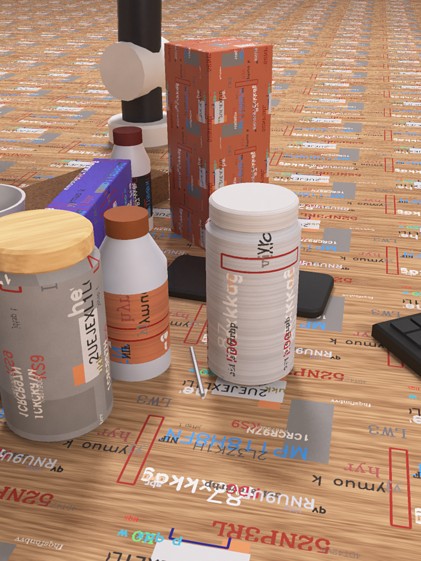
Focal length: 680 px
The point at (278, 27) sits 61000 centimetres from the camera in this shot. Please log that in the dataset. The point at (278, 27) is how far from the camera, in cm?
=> Roughly 231.9 centimetres. The 61000 centimetres figure must have the wrong number or unit.
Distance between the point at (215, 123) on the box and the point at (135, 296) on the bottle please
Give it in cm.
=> 23.6 centimetres
